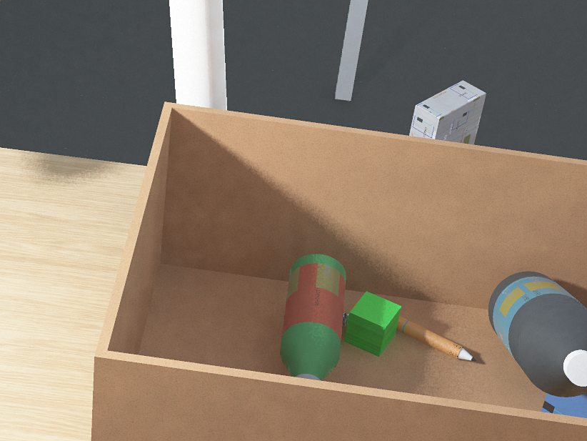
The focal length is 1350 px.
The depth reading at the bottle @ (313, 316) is 1.39 metres.
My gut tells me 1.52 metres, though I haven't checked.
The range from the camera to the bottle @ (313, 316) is 1.39 metres.
